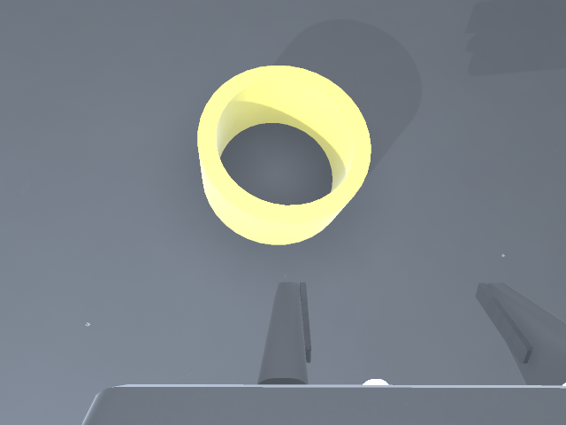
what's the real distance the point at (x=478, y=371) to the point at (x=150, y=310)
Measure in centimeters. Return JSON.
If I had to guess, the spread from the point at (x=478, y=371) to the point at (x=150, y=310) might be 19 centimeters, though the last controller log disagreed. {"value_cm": 20}
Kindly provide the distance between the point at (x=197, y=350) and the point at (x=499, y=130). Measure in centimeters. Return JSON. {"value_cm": 26}
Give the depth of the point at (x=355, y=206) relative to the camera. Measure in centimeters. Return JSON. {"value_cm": 27}
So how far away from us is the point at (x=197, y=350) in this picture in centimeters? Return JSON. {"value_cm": 23}
